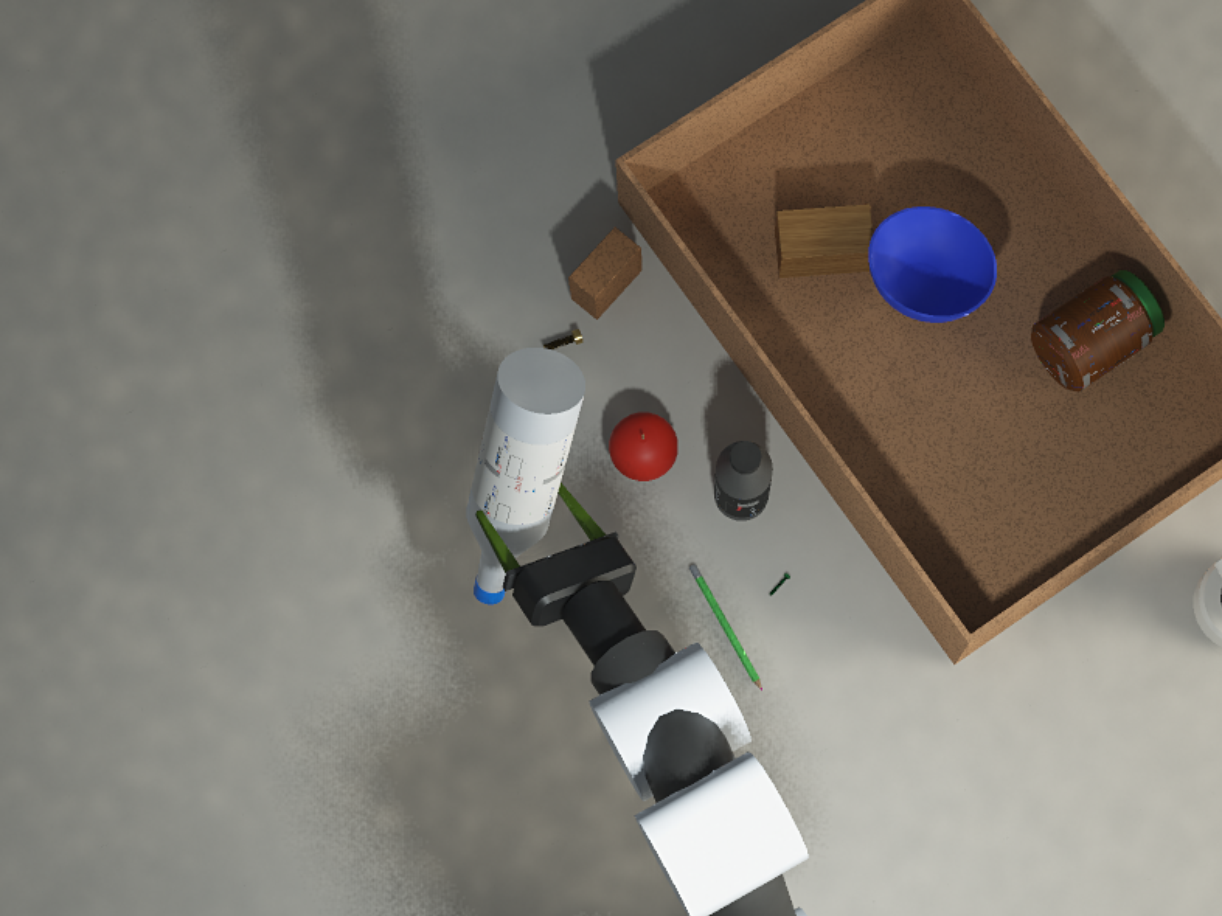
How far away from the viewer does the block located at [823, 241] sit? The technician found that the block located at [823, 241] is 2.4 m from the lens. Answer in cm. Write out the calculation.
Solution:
Distance from the camera = 240.0 cm (your figure)
No estimate is needed, so the answer is 240.0 cm.
